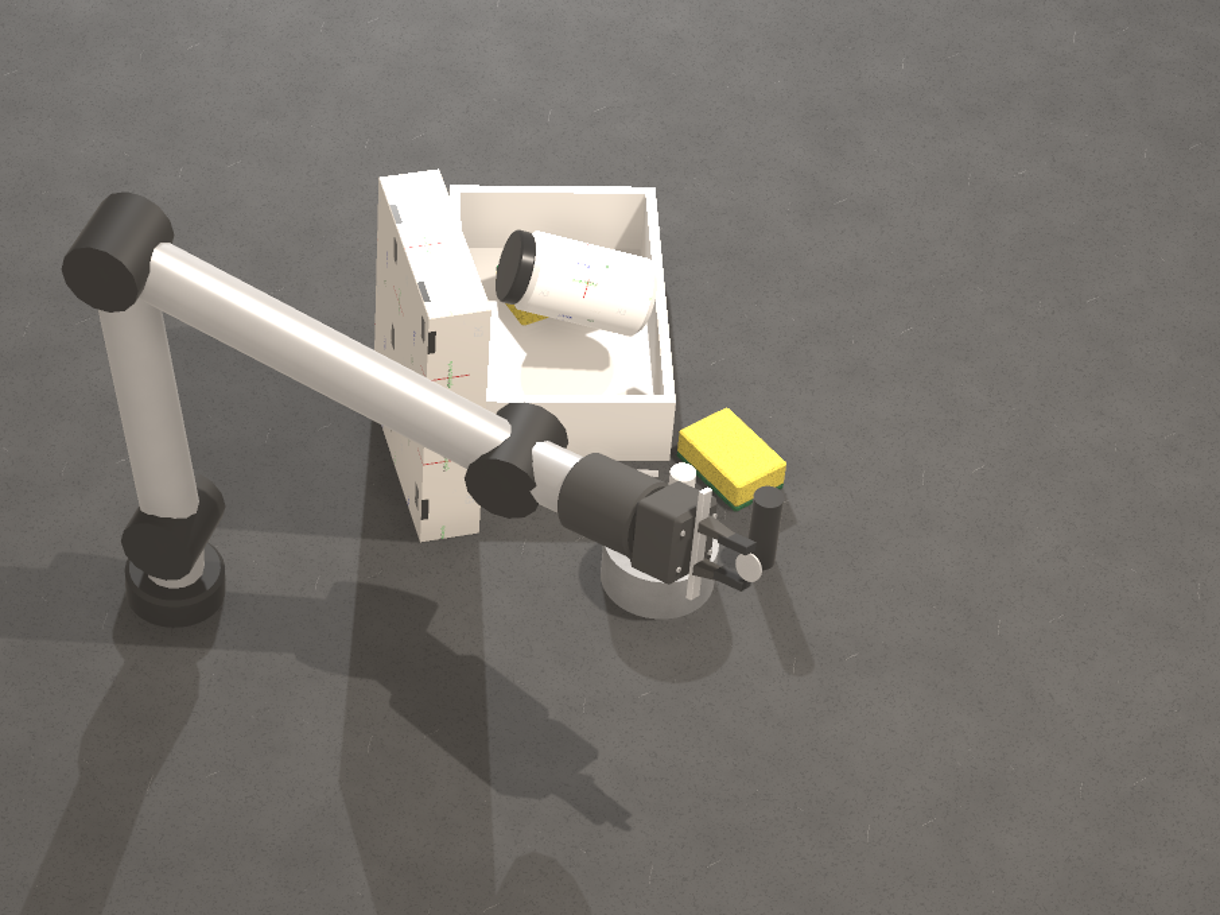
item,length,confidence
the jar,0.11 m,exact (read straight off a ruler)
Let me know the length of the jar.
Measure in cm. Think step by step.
Actual size ≈ 11.0 cm (given)
Answer: 11.0 cm
